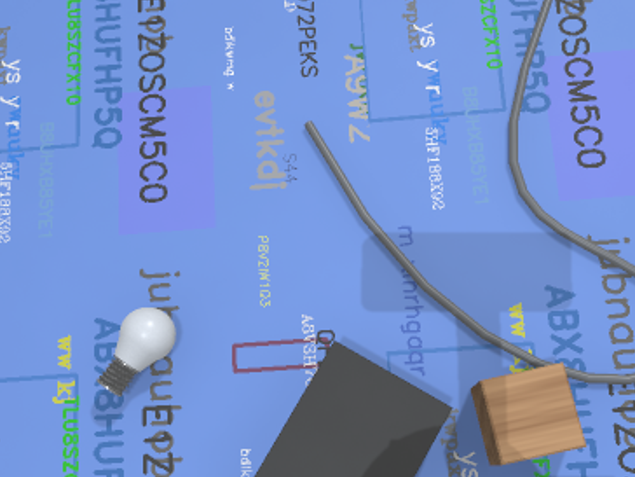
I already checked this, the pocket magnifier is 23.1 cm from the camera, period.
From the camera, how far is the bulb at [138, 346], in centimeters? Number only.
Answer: 34.4
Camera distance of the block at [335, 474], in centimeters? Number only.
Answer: 31
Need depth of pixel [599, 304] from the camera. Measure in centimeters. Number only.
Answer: 35.8
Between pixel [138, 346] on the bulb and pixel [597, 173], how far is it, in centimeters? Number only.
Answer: 22.9
